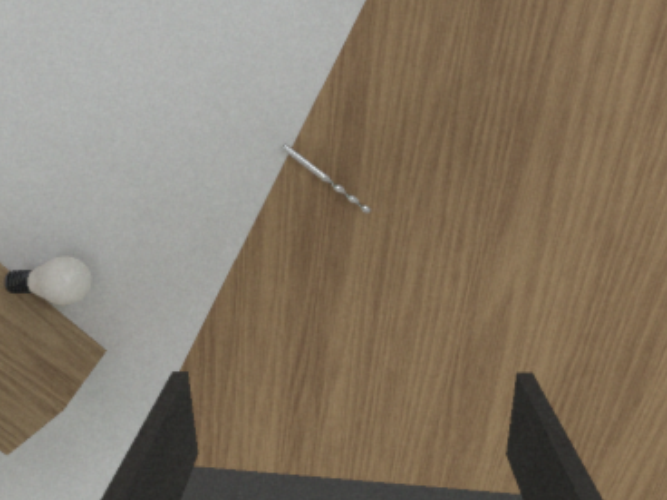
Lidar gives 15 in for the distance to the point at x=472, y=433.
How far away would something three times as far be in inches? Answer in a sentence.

That would be 45 in.

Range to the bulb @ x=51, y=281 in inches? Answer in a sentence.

It's 12.1 in away.

